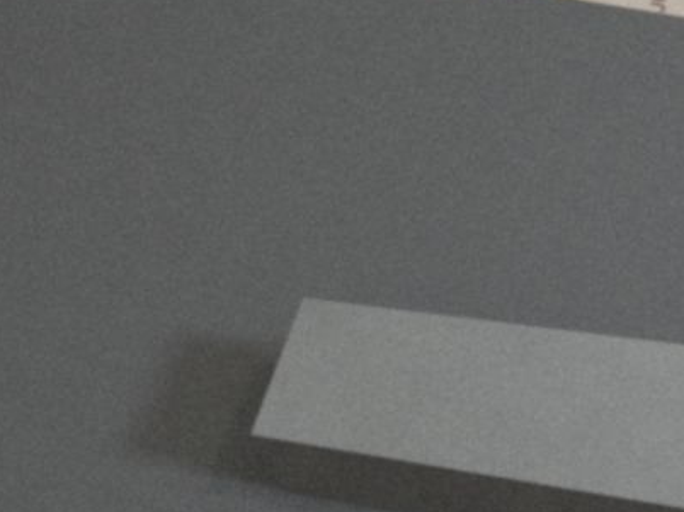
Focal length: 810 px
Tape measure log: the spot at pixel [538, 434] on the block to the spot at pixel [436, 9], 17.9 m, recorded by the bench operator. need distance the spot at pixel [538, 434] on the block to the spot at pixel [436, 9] That 17.9 m doesn't fit this picture. I'd estimate 17.9 cm.
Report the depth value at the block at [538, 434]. 14.5 cm.
